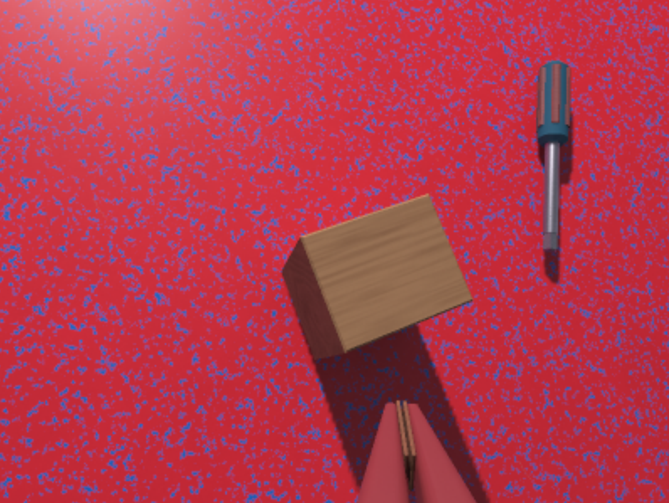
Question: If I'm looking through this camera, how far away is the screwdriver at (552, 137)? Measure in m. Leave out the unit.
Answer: 0.326

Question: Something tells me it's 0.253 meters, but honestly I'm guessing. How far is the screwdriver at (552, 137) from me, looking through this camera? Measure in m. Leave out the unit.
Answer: 0.326

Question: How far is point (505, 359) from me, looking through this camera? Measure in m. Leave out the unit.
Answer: 0.306

